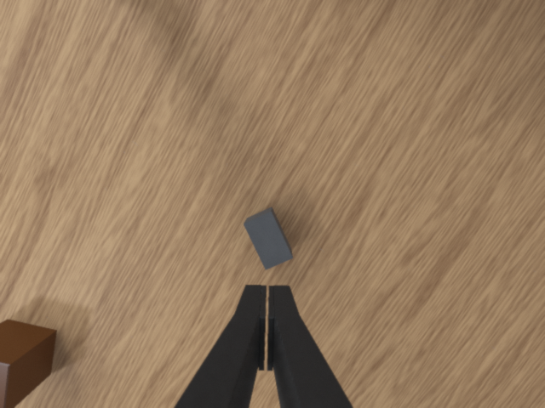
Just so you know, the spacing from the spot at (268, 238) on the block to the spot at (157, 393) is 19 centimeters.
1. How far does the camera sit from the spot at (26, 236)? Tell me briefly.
Depth: 23.8 centimeters.
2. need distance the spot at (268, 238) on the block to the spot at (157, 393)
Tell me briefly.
I get 19 centimeters.
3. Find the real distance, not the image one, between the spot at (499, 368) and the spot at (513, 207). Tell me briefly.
I get 14.6 centimeters.
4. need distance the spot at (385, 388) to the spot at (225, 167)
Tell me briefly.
I get 24.6 centimeters.
